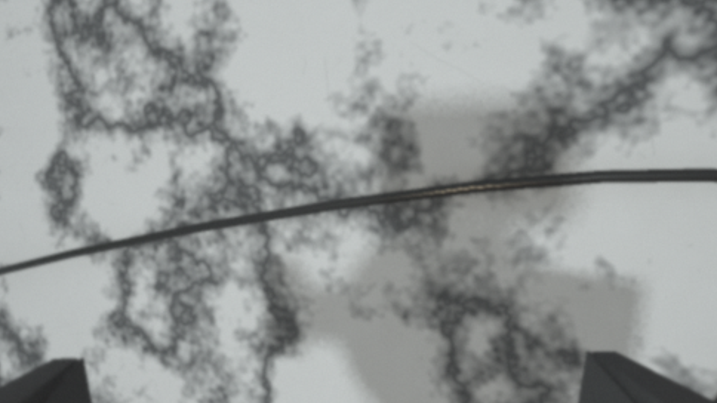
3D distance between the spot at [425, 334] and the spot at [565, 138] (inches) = 4
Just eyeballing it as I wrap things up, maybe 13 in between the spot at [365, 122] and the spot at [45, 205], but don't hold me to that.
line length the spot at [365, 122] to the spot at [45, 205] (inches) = 7.8
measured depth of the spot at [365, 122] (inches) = 7.8
